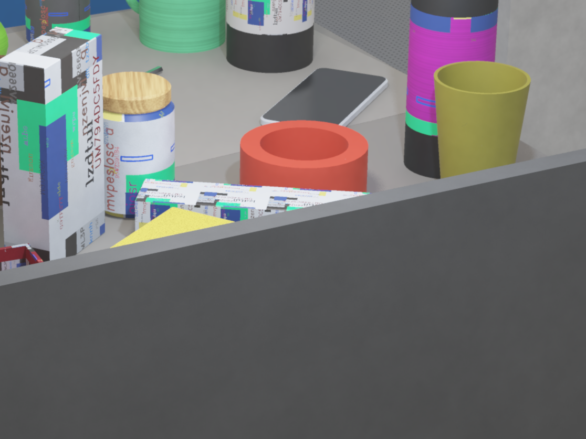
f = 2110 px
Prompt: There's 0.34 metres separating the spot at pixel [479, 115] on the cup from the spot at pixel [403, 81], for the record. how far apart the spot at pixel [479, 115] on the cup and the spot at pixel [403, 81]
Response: 0.34 metres

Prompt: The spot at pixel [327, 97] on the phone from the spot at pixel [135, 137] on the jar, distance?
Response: 0.33 metres

